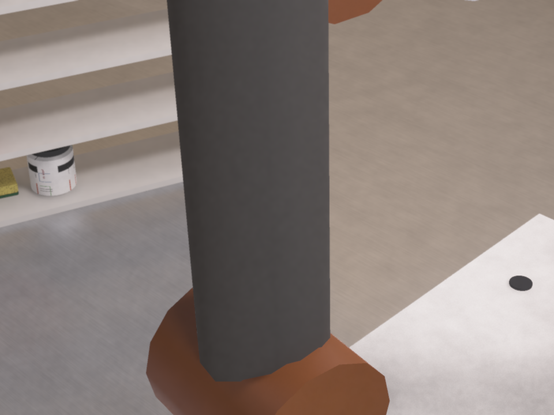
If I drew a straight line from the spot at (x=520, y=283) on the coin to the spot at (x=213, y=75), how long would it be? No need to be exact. 54 cm
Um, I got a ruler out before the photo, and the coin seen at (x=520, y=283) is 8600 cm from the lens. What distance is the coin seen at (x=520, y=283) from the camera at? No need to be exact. That 8600 cm doesn't fit this picture. I'd estimate 91 cm.
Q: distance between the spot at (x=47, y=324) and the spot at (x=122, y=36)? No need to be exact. 59 cm
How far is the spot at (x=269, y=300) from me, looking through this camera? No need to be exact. 49 cm
